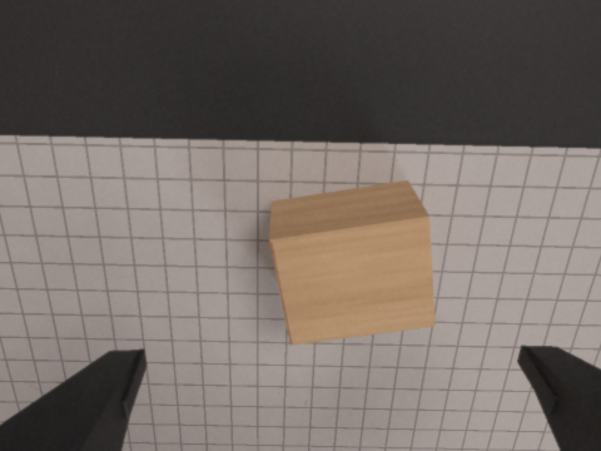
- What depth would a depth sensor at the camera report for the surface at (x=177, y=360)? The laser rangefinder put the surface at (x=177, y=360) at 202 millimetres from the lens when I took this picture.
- That's 202 millimetres.
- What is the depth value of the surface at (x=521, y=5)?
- That's 151 millimetres.
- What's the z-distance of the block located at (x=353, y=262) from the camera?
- It's 150 millimetres away.
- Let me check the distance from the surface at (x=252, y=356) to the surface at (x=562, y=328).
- It comes to 118 millimetres.
